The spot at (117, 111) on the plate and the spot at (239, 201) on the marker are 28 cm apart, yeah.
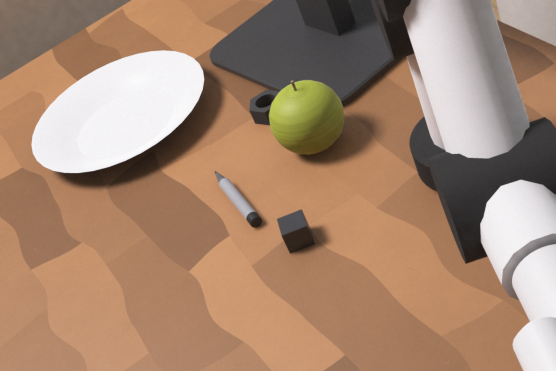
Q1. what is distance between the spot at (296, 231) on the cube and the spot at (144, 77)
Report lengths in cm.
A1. 39.6 cm

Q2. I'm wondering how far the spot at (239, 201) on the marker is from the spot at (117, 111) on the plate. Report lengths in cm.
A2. 28 cm

